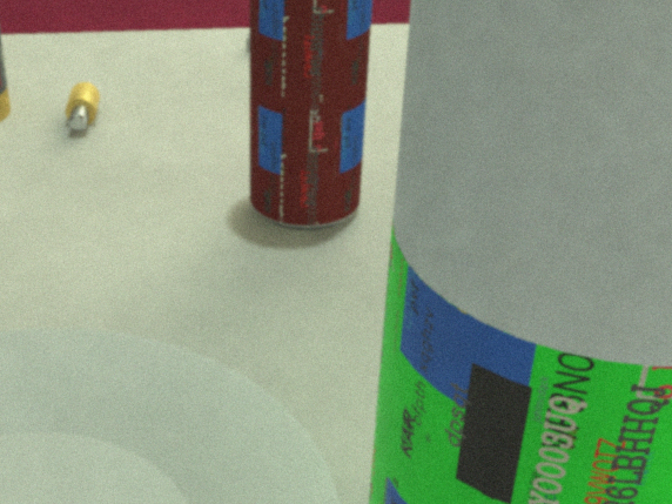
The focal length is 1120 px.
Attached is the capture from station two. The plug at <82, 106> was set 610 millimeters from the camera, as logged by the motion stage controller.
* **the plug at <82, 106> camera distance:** 610 millimeters
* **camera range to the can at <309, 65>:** 485 millimeters
